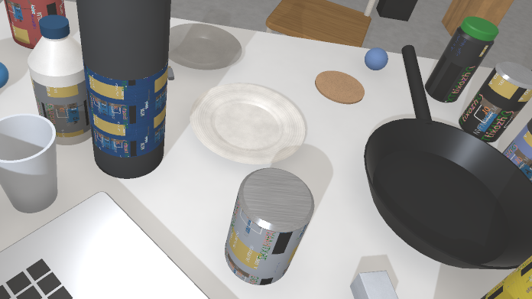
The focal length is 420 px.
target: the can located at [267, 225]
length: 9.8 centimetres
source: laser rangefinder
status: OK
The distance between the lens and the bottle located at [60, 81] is 37.1 centimetres.
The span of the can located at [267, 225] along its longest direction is 9.8 centimetres.
